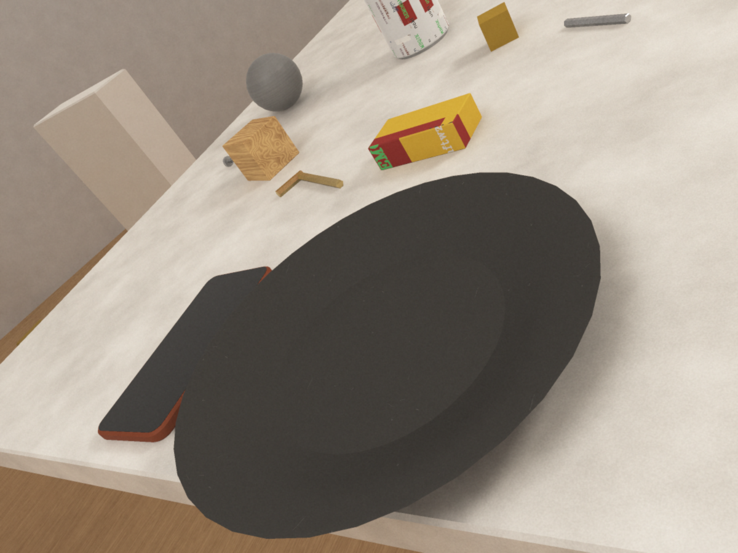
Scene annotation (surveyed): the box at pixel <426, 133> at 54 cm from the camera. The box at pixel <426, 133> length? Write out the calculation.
Depth = 54.0 cm (given)
Opposite edges: (369, 152), (481, 116)
Size in the image = sqrt((481 - 369)^2 + (152 - 116)^2) = 118 px
Focal length ≈ 640 px
Physical size = depth * size in the image / focal length = 54.0 * 118 / 640 = 10.0 cm
